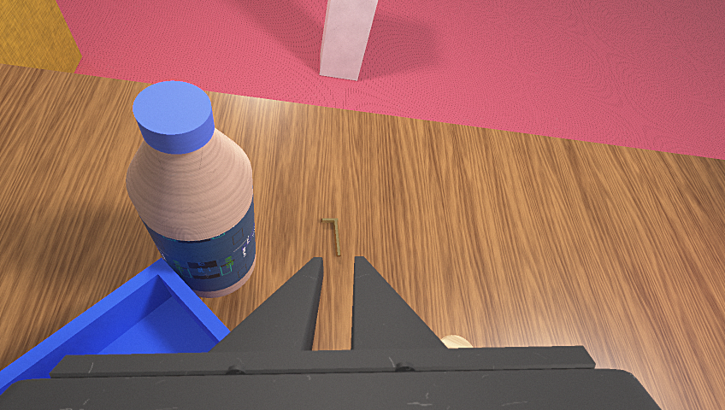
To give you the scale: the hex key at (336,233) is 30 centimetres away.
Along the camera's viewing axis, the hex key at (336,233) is 30 centimetres out.
